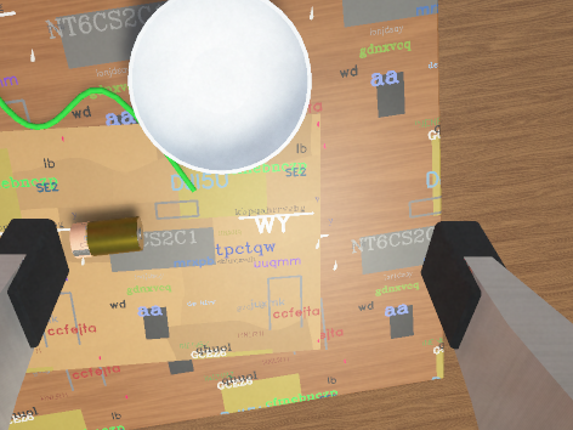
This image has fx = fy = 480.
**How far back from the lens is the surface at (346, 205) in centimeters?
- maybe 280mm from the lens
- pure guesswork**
48.7

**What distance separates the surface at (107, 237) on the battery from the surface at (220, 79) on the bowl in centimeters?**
17.5

